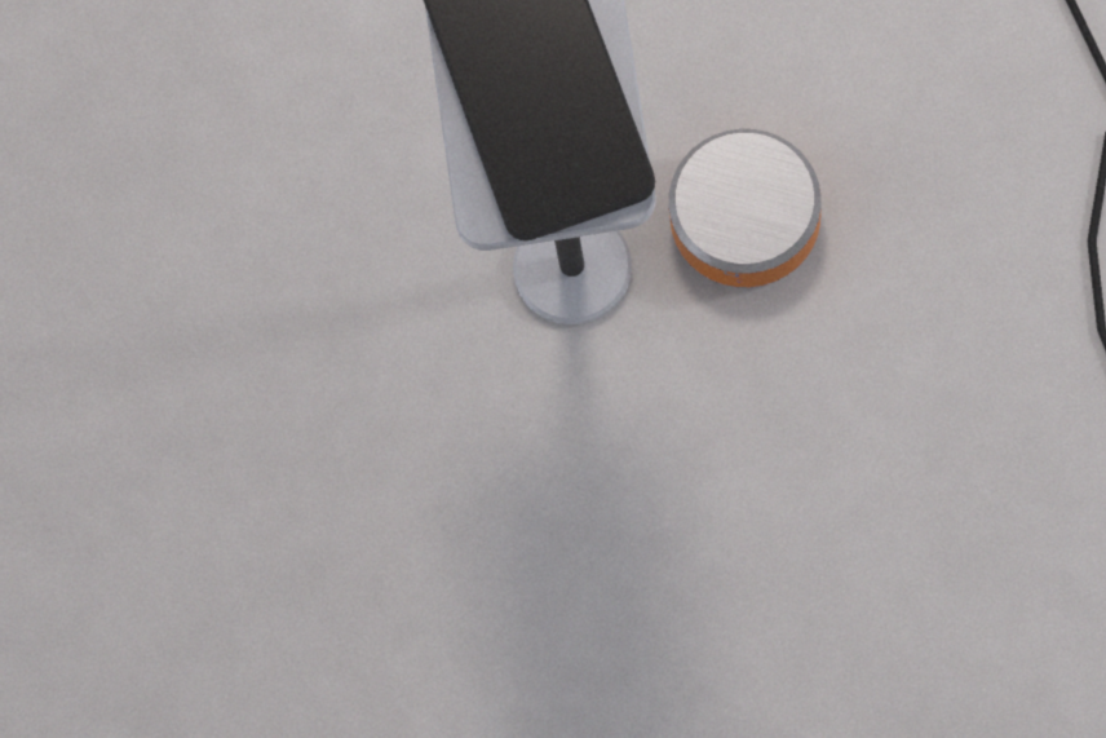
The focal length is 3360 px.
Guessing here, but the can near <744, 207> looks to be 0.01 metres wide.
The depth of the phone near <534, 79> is 1.59 metres.
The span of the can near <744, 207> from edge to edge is 0.08 metres.
